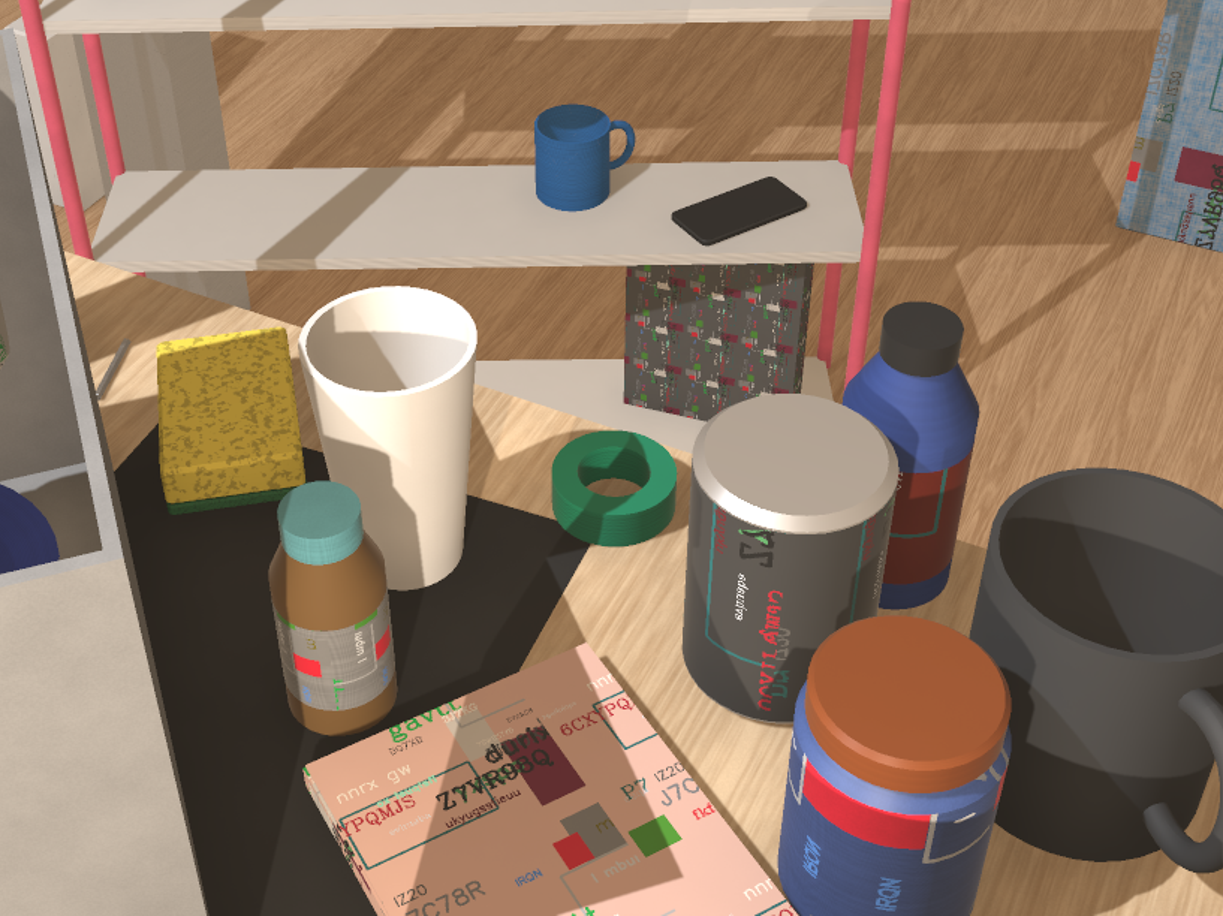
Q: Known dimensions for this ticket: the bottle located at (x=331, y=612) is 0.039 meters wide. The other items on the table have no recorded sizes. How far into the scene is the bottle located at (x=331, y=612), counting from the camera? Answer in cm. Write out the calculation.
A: Real span ≈ 3.9 cm (your figure)
Edge pixels: (274, 616), (388, 600)
Apparent span = √((388 - 274)² + (616 - 600)²) = 115 px
Focal length ≈ 1720 px
Depth = focal length · real span / apparent span = 1720 · 3.9 / 115 = 58.3 cm
